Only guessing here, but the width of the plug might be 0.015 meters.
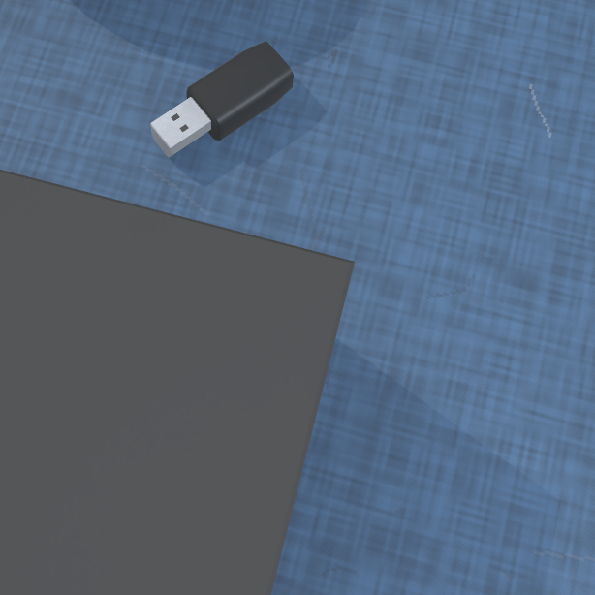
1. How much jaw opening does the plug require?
0.014 meters
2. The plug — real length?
0.036 meters
